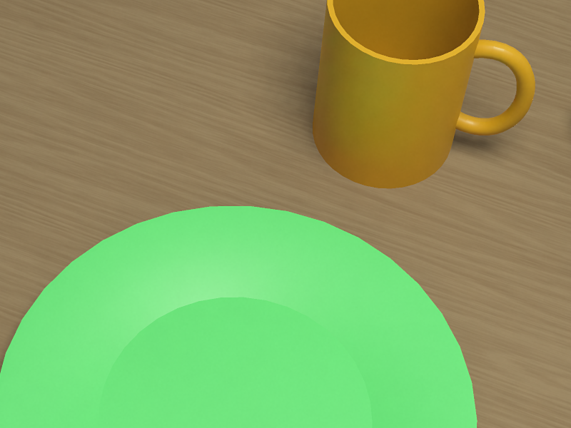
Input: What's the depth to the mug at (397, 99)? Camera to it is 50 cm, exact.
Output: 50 cm
